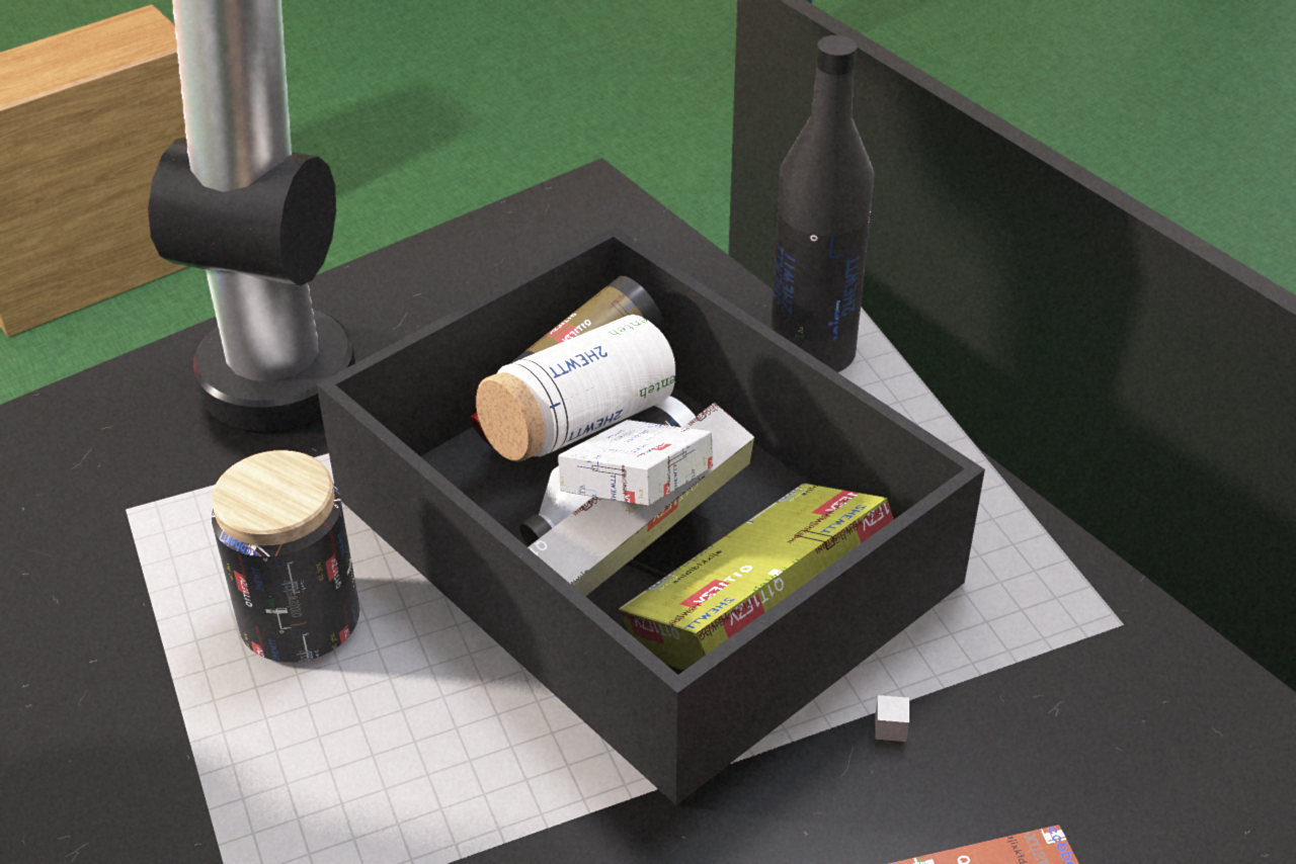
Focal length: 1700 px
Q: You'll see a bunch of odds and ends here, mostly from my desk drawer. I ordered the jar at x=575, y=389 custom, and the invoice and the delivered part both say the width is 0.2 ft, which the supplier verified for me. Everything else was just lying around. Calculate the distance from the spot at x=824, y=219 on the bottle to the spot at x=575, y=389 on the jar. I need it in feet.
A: about 0.8 ft
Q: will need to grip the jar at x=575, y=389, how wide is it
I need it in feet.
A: 0.2 ft
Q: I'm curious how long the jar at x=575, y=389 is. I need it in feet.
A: about 0.4 ft
